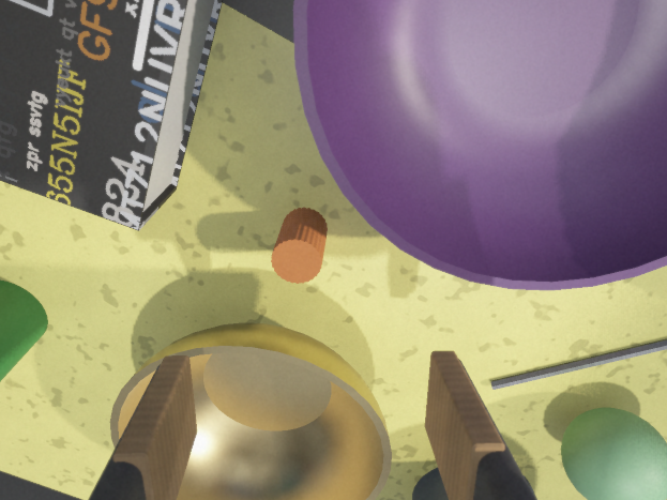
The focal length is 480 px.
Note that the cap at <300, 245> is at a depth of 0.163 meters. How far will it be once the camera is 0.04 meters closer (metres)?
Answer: 0.123 meters
